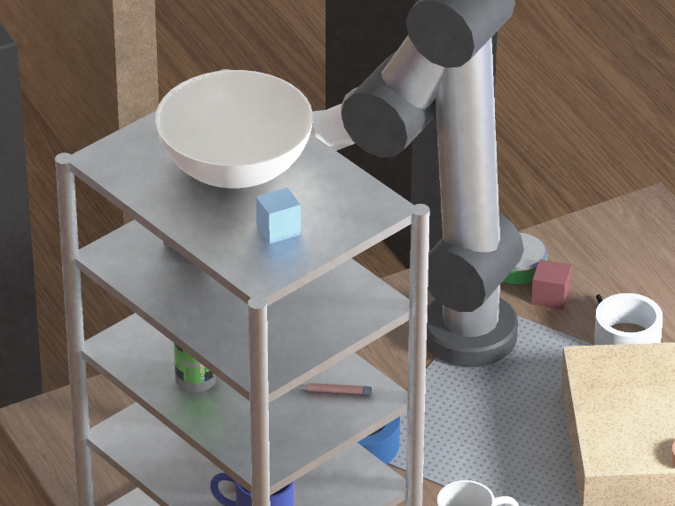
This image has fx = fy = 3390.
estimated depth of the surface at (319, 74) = 657 cm
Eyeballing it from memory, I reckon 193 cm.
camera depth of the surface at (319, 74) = 657 cm
